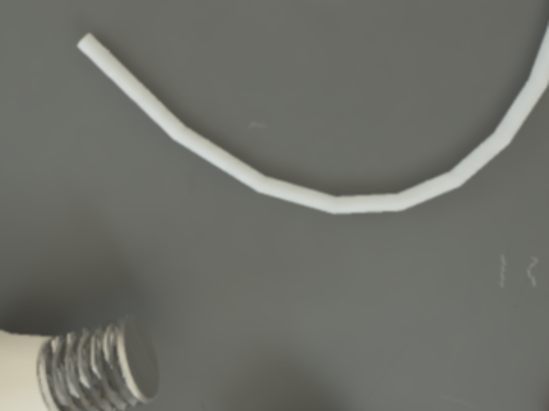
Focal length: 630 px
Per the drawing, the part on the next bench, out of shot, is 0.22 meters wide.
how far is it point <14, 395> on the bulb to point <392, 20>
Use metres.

The 3D distance between point <14, 395> on the bulb and point <392, 20> comes to 0.14 meters.

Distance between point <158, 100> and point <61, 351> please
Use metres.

Going straight from point <158, 100> to point <61, 351> covers 0.07 meters.

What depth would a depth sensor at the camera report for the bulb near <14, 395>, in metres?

The depth at the bulb near <14, 395> is 0.17 meters.

